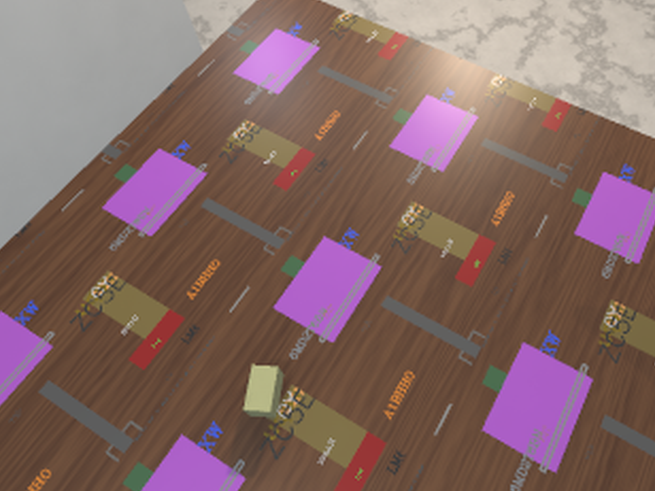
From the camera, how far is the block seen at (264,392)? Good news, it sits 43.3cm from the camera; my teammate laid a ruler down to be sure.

43.3cm

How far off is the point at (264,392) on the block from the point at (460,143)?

roughly 31.1cm

